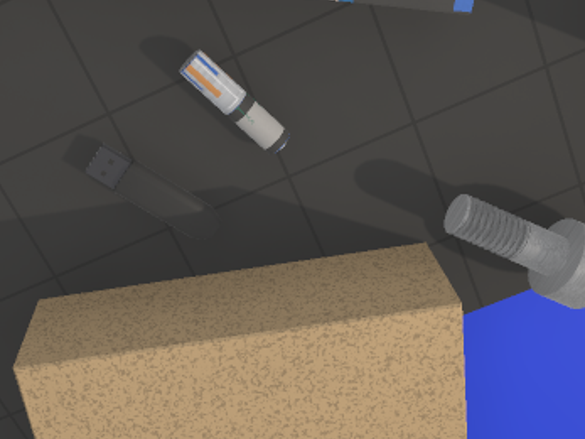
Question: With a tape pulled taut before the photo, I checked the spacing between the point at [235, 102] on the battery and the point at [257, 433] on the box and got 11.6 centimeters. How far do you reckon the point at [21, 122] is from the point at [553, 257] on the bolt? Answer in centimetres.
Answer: approx. 19.6 centimeters

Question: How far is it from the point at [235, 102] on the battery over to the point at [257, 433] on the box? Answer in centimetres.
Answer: 11.6 centimeters

